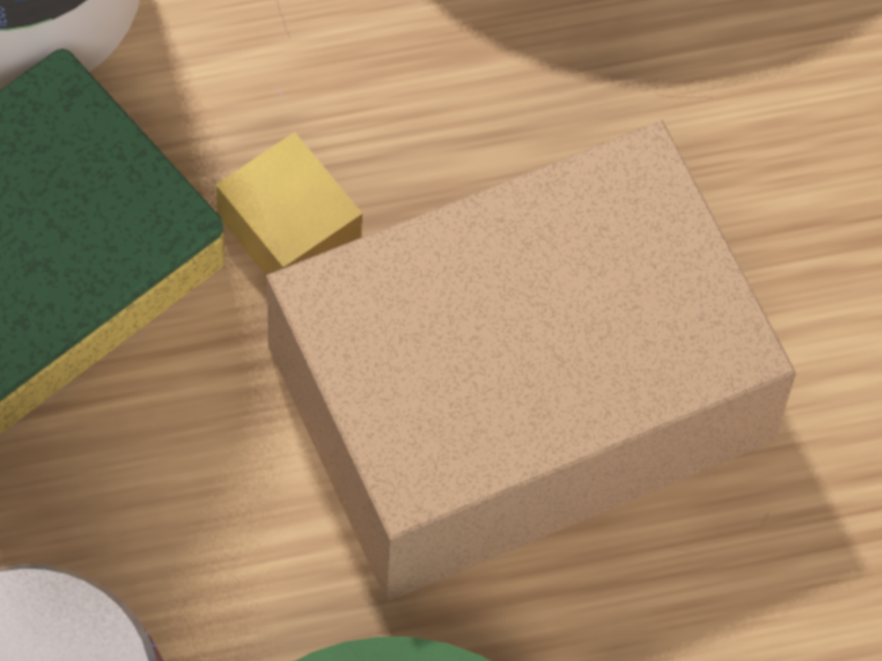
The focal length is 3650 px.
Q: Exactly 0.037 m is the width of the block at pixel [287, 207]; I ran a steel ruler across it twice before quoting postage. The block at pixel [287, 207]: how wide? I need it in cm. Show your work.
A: True size ≈ 3.7 cm, as given
So the width is 3.7 cm.
